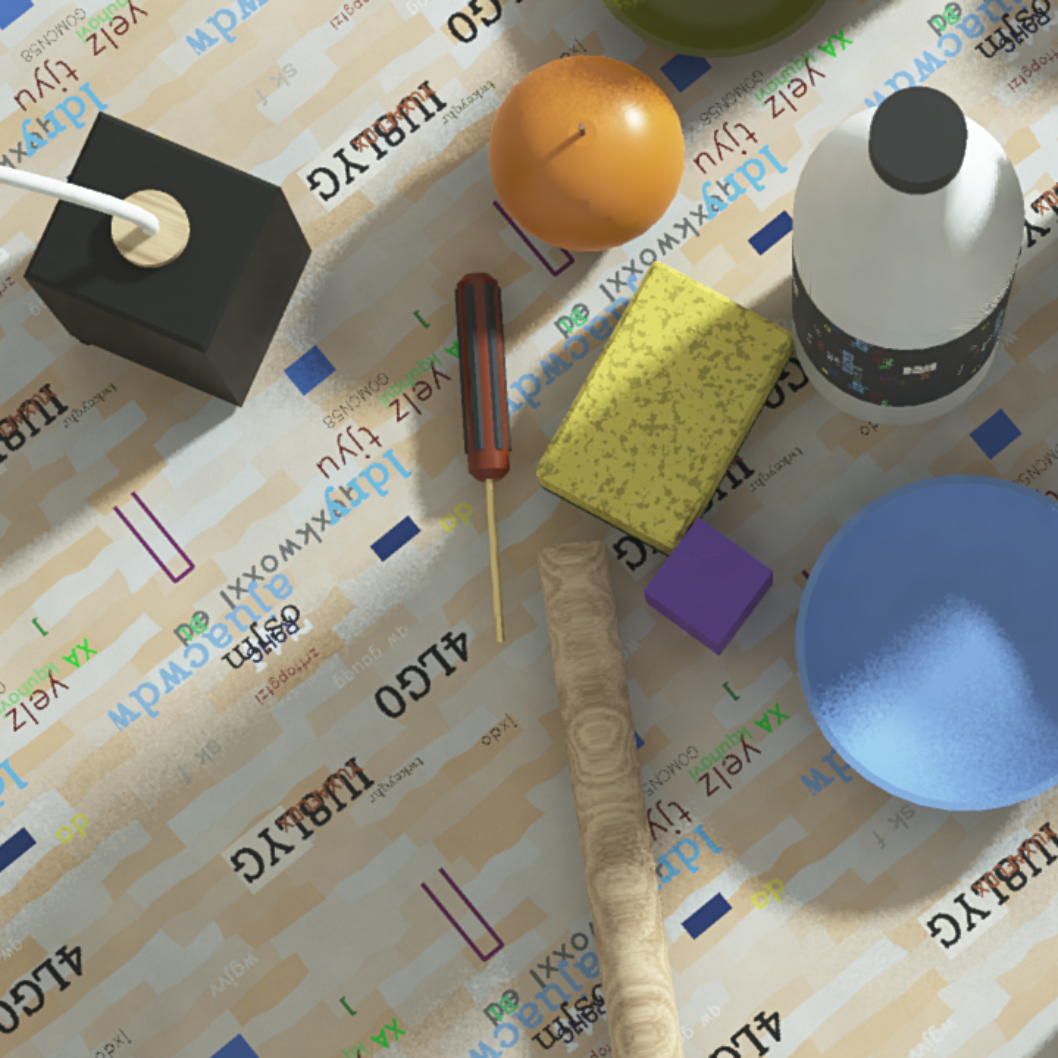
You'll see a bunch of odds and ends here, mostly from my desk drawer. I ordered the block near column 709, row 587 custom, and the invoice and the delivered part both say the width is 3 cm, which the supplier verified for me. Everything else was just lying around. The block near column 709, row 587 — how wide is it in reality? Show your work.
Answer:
Real size = 3.0 cm (your figure)
There's nothing to calculate: the width is 3.0 cm.
